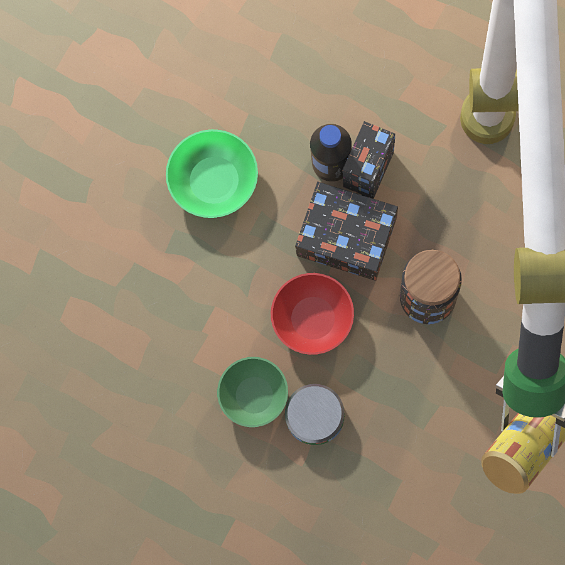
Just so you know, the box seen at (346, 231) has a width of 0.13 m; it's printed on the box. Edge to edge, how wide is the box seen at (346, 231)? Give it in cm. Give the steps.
Real span ≈ 13.0 cm, as given
Answer: 13.0 cm
